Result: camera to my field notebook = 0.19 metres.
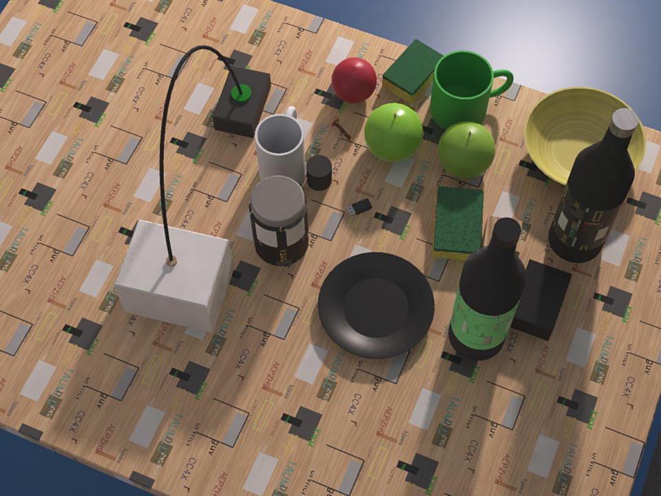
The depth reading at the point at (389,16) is 2.62 metres.
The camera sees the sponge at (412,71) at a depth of 1.65 metres.
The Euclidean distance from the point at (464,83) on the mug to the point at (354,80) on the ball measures 0.17 metres.
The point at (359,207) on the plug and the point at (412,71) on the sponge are 0.23 metres apart.
